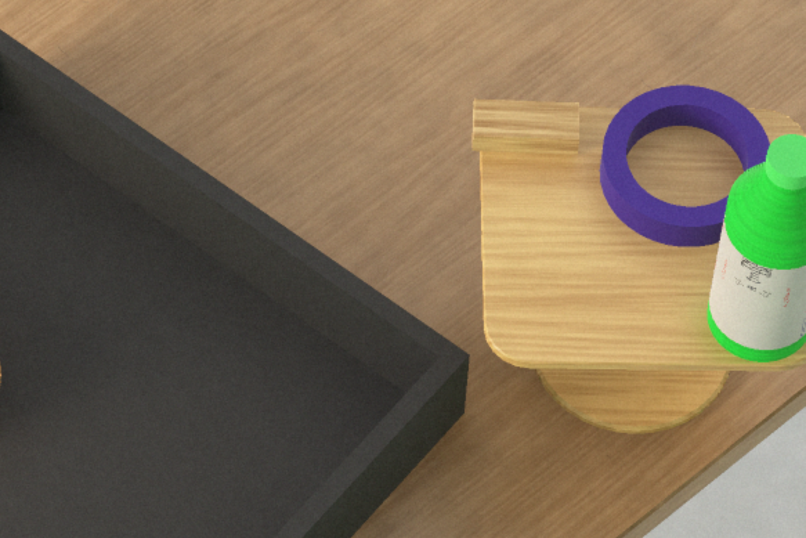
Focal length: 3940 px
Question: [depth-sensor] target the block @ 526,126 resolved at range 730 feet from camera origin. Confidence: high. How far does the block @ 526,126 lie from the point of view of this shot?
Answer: Roughly 8.1 feet. The 730 feet figure must have the wrong number or unit.

